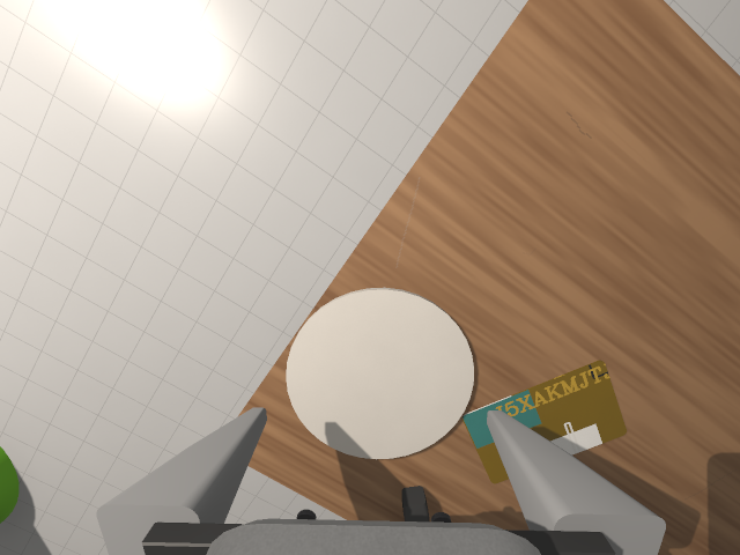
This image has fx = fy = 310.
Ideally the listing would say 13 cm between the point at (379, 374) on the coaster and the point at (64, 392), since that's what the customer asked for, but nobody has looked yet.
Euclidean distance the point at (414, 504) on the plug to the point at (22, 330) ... 23.9 cm
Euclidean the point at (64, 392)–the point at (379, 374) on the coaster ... 18 cm
